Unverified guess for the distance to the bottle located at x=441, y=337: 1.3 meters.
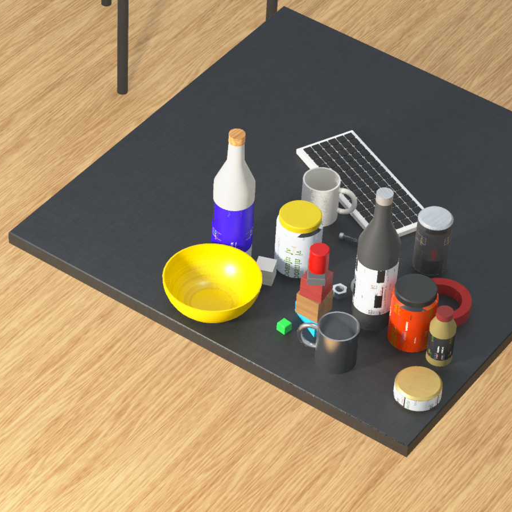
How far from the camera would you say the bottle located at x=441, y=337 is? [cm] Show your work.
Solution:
Real span ≈ 4.7 cm
Opposite edges: (428, 334), (455, 337)
Apparent span = √((455 − 428)² + (337 − 334)²) = 27 px
Focal length ≈ 2300 px
Depth = focal length × real span / apparent span = 2300 × 4.7 / 27 = 400.4 cm
